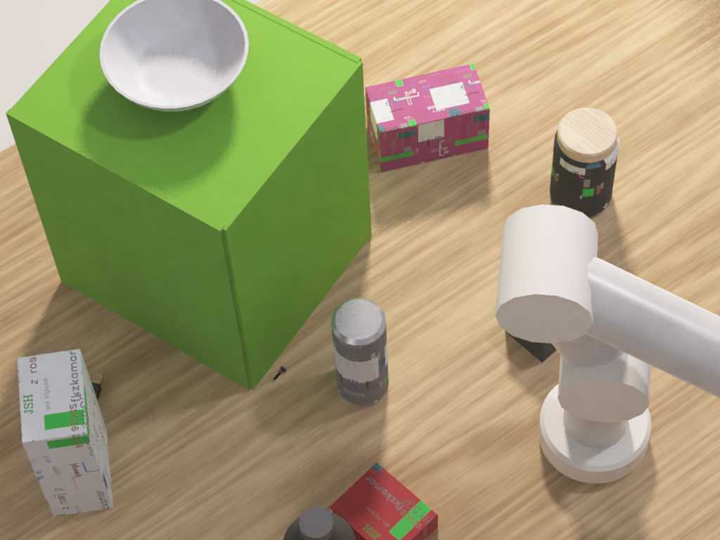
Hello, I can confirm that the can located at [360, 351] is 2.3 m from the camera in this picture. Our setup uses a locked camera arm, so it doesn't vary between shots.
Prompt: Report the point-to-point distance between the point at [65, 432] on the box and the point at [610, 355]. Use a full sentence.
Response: A straight line from the point at [65, 432] on the box to the point at [610, 355] would be 0.64 m long.

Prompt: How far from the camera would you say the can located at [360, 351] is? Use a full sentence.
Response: The camera is separated from the can located at [360, 351] by 2.3 m.

